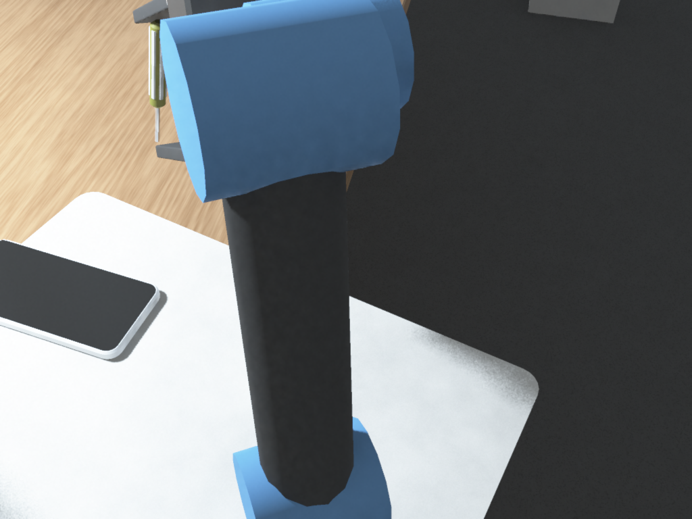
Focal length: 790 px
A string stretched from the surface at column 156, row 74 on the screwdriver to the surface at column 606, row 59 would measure 178.1 centimetres.
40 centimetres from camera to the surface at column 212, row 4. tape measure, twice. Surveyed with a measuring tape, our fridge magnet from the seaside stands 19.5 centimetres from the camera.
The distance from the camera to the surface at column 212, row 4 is 40 centimetres.
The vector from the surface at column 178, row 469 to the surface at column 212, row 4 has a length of 26.3 centimetres.
